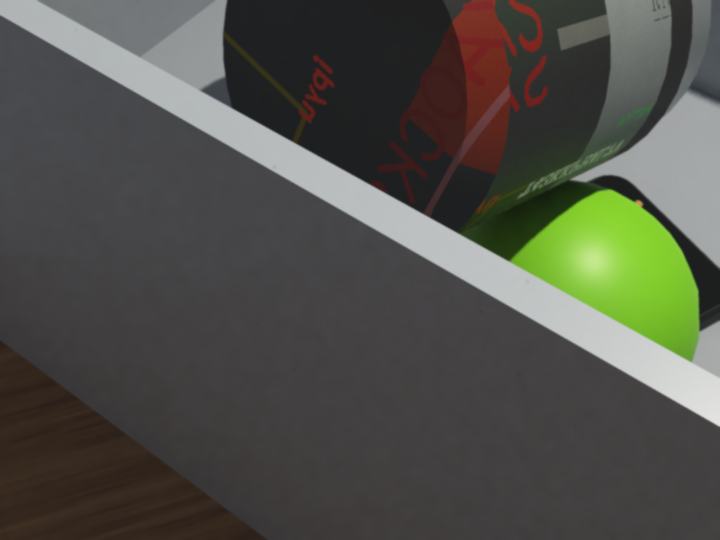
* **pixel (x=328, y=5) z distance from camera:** 8.8 inches
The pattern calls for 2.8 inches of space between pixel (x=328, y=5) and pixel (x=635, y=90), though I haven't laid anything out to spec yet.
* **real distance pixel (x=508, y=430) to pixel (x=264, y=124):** 4.2 inches
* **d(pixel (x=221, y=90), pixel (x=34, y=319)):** 5.9 inches
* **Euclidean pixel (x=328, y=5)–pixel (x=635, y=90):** 3 inches
